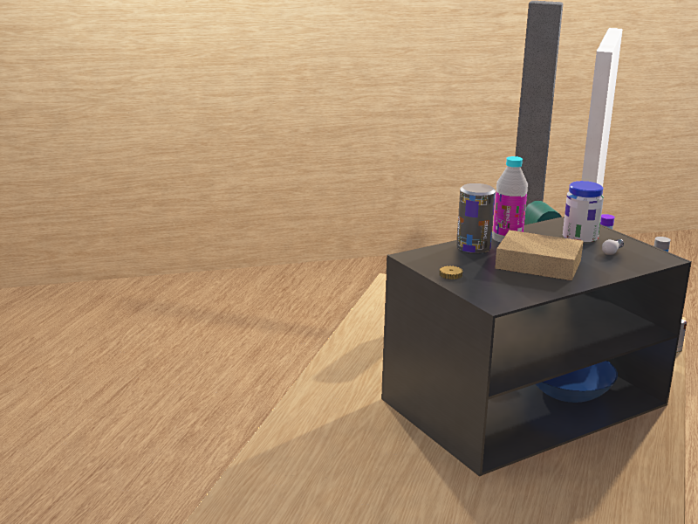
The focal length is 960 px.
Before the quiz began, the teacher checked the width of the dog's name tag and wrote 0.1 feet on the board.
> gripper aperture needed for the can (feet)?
0.2 feet
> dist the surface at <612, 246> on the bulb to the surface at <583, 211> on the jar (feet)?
0.3 feet
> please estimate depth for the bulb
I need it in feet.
5.9 feet
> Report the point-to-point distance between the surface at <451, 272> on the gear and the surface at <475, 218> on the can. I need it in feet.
0.5 feet
